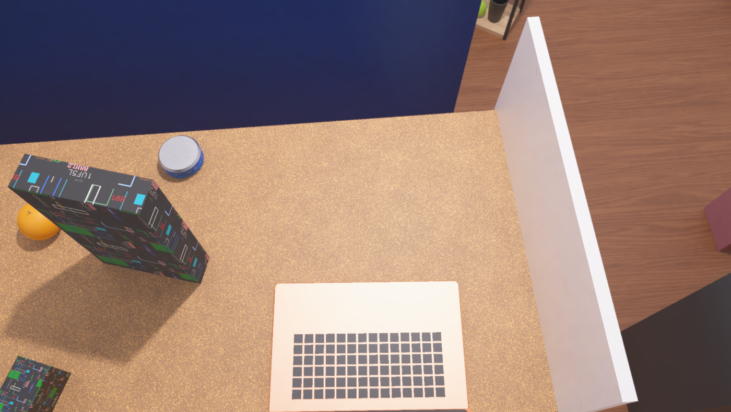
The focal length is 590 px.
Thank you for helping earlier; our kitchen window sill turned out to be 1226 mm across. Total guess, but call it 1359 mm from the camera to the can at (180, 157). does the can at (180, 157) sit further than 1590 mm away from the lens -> No.
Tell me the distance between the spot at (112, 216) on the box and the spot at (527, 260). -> 732 mm.
